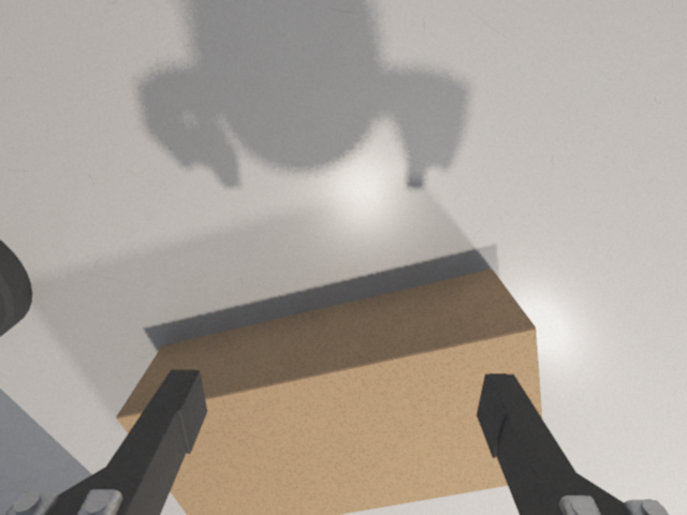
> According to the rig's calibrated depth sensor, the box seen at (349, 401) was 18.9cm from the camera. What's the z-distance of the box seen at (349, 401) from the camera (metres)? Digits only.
0.189
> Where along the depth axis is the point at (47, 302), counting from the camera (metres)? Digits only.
0.23
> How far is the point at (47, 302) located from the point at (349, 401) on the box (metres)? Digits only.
0.186
